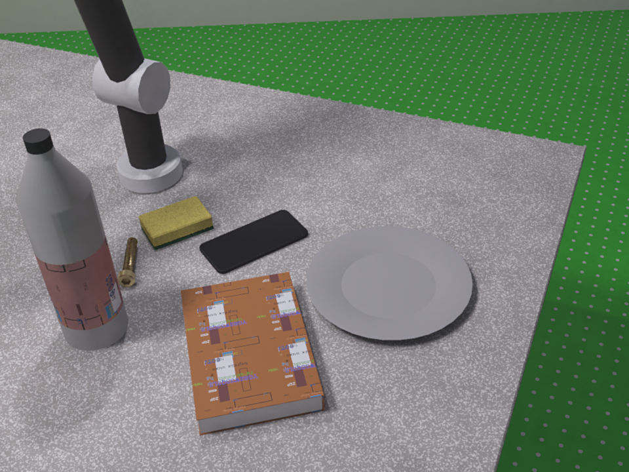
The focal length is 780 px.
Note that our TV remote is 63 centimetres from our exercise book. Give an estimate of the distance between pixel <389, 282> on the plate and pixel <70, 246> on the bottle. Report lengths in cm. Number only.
44.2
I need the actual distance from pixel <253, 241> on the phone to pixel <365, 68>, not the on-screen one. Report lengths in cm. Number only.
195.1
